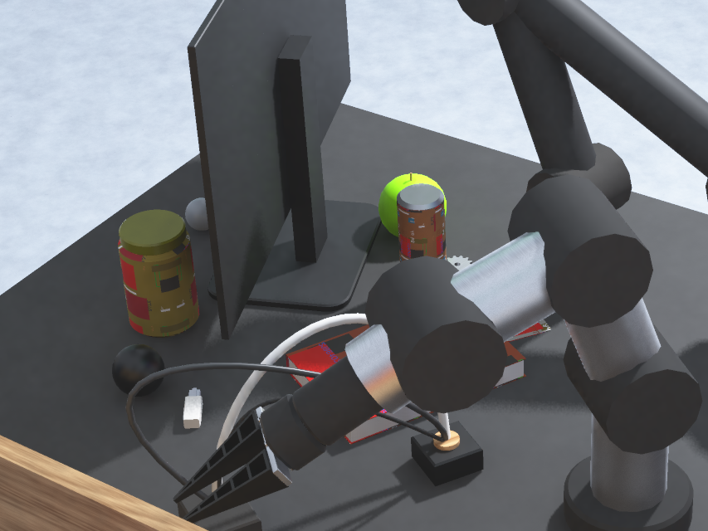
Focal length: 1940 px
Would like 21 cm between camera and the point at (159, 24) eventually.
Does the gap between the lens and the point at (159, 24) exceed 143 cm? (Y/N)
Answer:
Y
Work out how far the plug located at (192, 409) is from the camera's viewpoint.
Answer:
206 cm
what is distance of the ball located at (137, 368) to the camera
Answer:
207 cm
